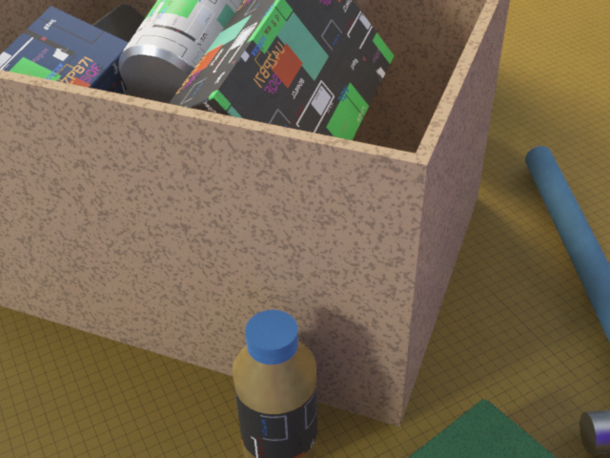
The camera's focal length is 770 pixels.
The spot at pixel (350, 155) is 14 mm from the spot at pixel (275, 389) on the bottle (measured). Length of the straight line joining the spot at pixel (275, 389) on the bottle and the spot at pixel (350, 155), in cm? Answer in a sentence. 14 mm can't be right. It looks like about 14.5 centimetres.
